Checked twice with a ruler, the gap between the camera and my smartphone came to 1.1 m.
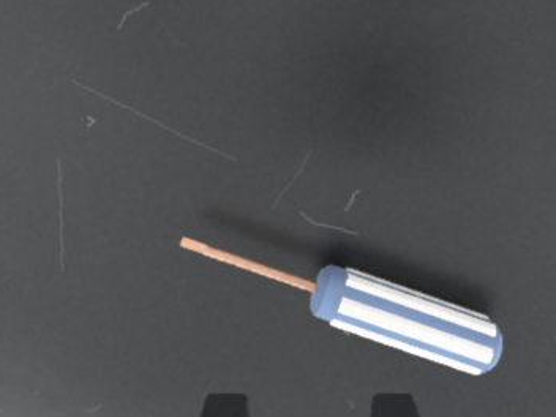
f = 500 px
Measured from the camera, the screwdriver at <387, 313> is 0.2 m away.
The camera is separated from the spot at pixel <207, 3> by 0.17 m.
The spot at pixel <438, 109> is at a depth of 0.17 m.
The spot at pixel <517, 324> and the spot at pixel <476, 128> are 0.09 m apart.
